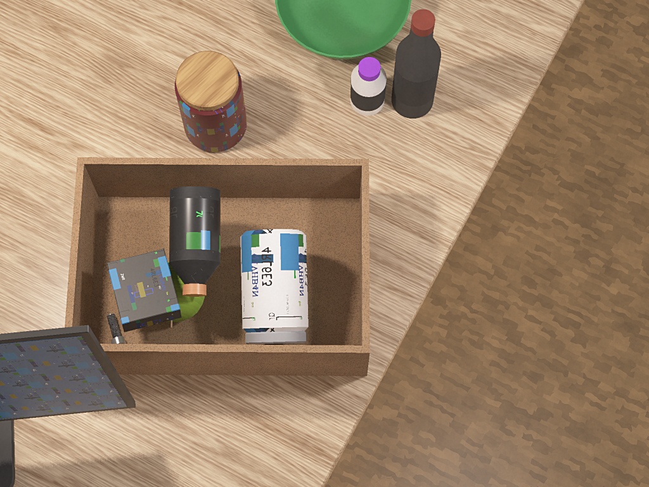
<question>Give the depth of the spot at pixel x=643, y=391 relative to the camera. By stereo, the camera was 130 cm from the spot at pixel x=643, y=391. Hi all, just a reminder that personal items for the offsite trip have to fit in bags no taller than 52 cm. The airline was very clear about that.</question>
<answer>130 cm</answer>
